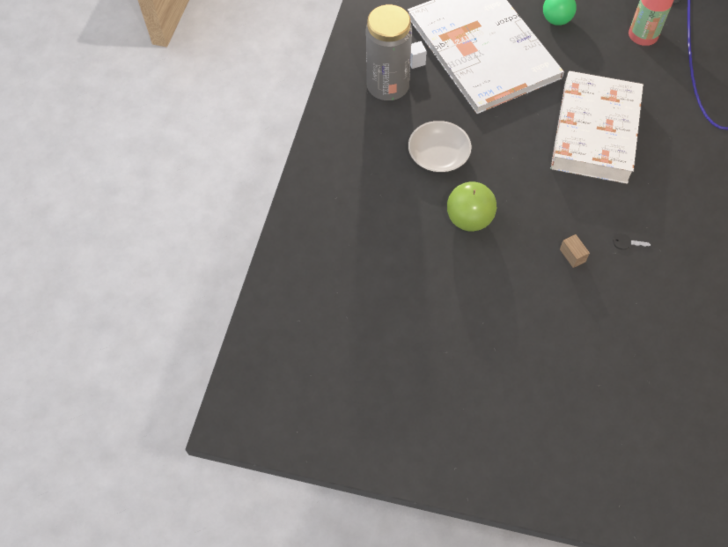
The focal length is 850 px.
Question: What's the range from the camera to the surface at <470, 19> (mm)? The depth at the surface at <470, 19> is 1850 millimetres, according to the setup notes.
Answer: 1850 millimetres.

